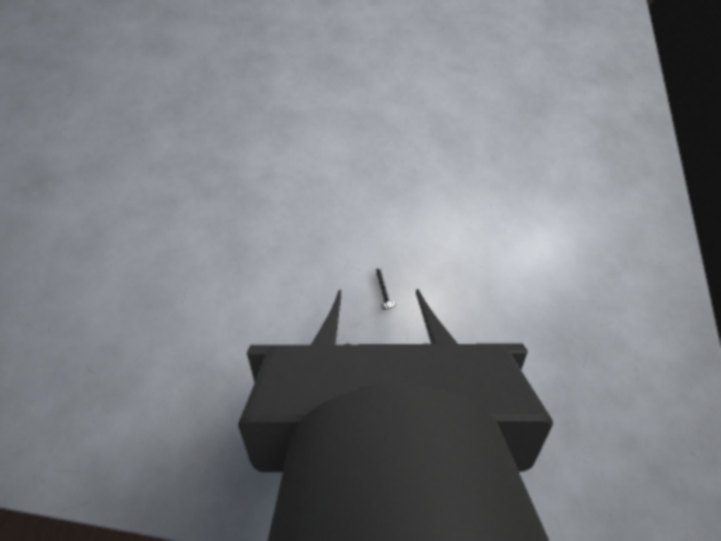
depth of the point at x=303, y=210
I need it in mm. approx. 263 mm
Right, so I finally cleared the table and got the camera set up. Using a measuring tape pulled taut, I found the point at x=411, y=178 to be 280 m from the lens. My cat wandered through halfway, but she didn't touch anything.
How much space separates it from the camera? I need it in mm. It looks closer to 278 mm, so I'd double-check that 280 m.
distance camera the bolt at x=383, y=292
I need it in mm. approx. 235 mm
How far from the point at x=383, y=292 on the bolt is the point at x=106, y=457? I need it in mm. approx. 228 mm
